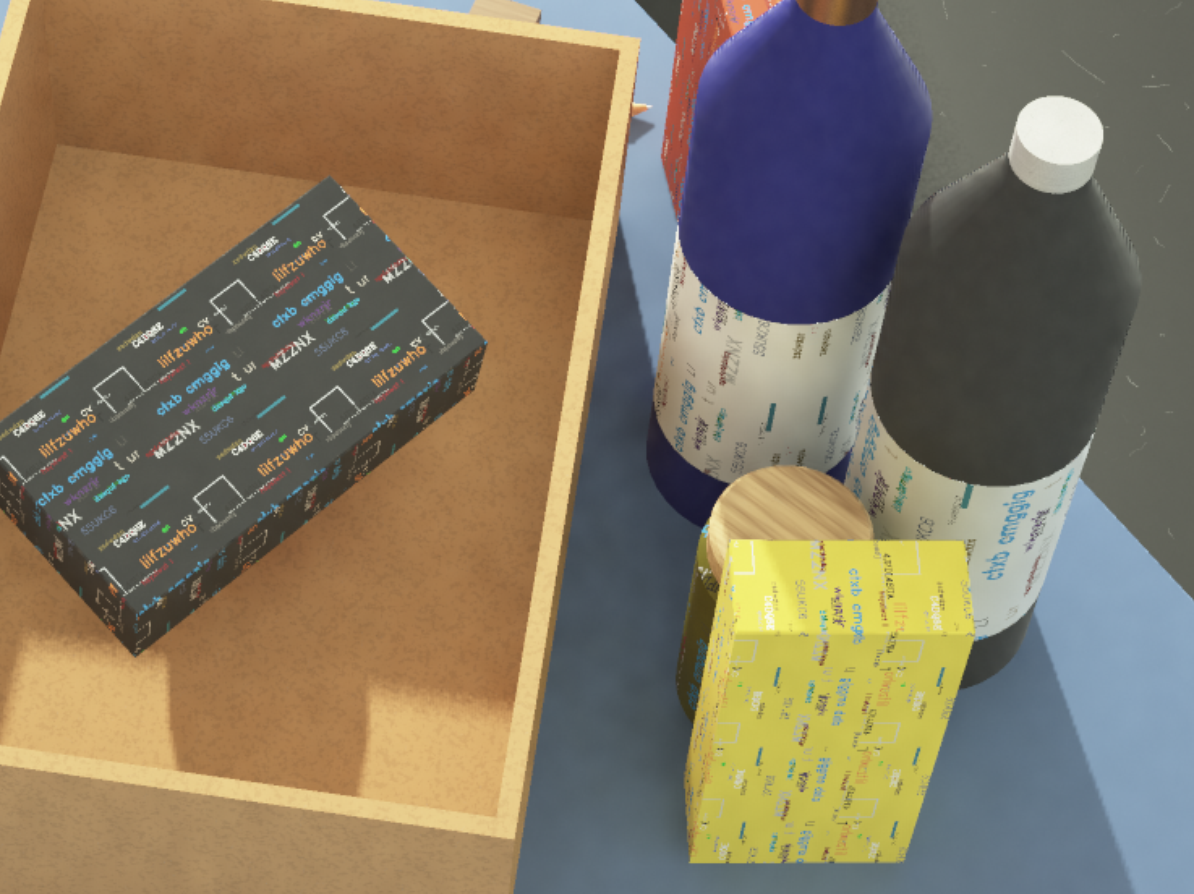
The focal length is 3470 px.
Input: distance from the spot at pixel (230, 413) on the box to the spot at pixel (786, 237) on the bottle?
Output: Approx. 0.22 metres
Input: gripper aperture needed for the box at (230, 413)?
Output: Approx. 0.1 metres
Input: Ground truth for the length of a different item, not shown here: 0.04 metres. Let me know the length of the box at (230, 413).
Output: Approx. 0.18 metres
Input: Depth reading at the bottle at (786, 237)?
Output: Approx. 1.29 metres
